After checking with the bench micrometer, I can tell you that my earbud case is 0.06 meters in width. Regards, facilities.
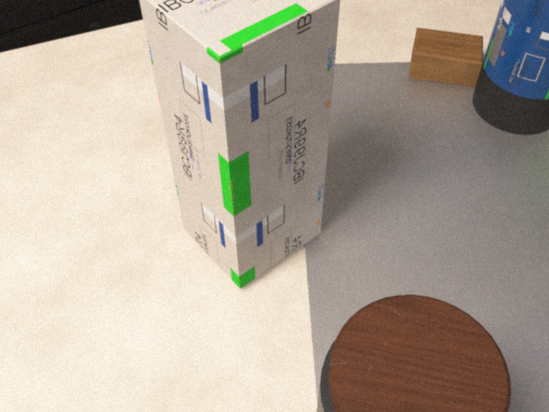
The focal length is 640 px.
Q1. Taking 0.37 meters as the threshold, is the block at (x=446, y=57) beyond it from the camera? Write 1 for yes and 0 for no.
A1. 1

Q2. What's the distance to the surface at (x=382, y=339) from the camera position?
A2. 0.27 meters.

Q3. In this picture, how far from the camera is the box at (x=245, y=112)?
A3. 0.32 meters.

